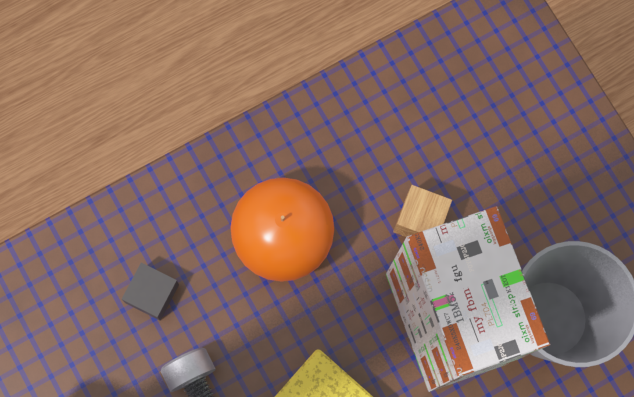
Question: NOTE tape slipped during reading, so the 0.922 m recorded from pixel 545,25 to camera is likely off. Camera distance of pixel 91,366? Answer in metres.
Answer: 0.942

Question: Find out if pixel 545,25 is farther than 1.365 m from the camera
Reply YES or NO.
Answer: NO

